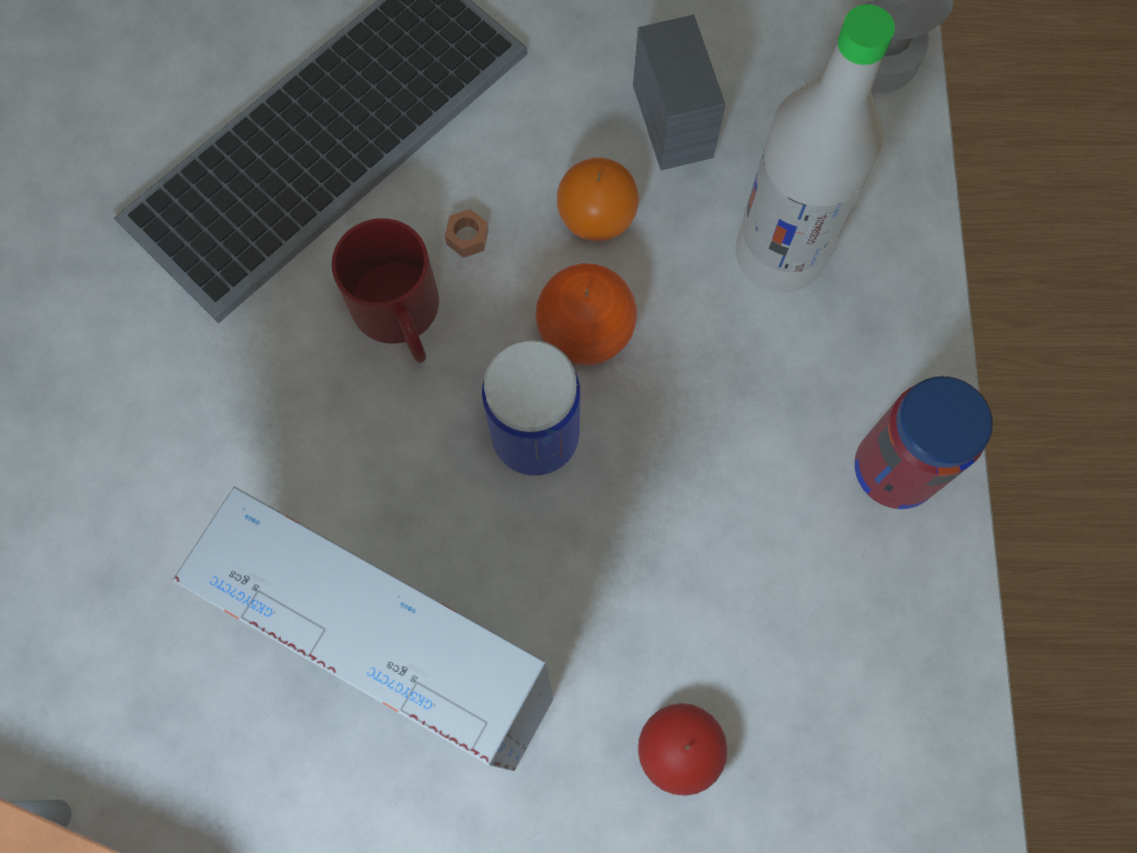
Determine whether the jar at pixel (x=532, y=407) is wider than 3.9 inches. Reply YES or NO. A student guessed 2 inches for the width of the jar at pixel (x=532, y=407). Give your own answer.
NO
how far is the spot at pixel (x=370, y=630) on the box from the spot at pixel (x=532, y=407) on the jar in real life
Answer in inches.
They're about 9.5 inches apart.
